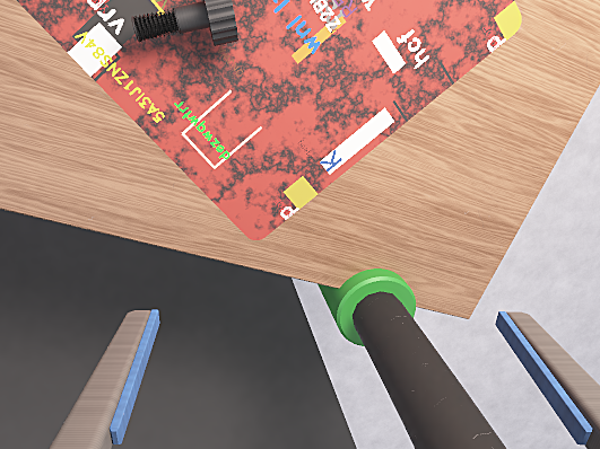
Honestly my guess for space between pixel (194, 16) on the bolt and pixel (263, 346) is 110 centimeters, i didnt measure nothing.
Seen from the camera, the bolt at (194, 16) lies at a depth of 35 centimeters.
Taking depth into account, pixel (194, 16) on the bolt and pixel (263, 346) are 68 centimeters apart.
